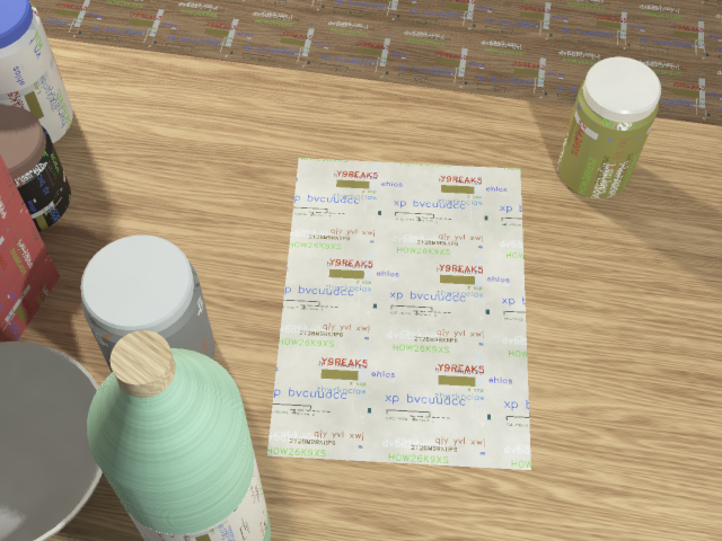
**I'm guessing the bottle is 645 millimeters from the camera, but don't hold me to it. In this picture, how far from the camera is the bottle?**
About 529 millimeters from the camera.

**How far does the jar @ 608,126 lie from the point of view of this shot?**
Around 840 millimeters.

